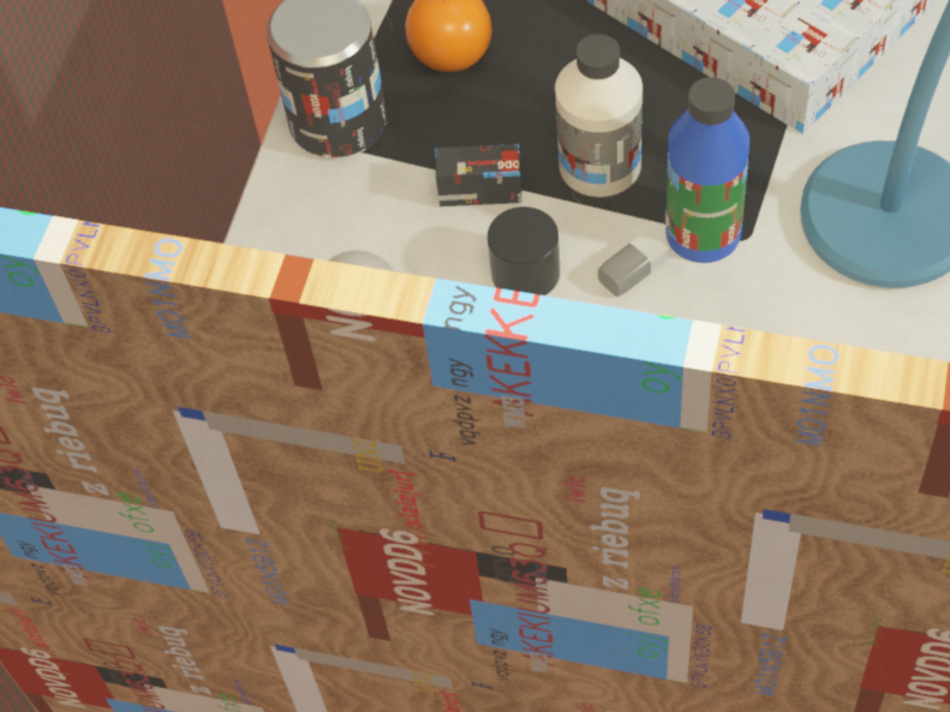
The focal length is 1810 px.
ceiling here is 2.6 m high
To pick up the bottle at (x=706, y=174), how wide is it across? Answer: The bottle at (x=706, y=174) has a width of 0.05 m.
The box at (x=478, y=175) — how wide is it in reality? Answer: The physical width of the box at (x=478, y=175) comes out to 0.04 m.
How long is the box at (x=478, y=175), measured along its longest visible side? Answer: The true length of the box at (x=478, y=175), not its pixel size, is 0.06 m.
